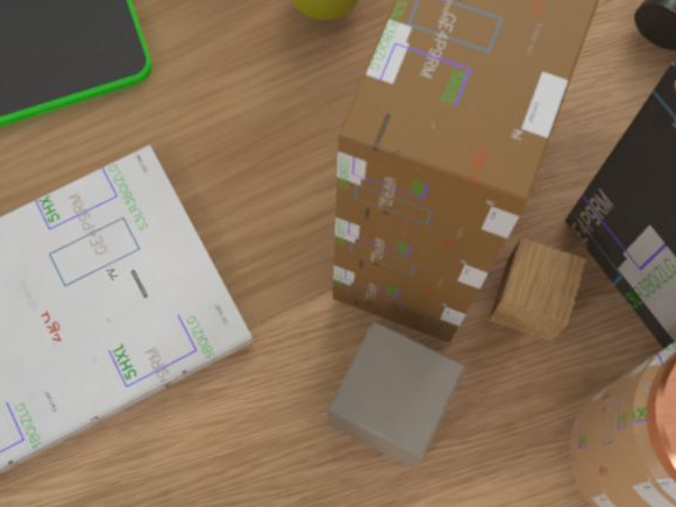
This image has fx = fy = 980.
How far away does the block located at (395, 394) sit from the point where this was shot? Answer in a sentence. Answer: The camera is 444 mm from the block located at (395, 394).
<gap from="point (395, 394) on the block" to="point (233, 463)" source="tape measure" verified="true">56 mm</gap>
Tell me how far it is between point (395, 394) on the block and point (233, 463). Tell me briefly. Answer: 56 mm, going by the figure you gave.
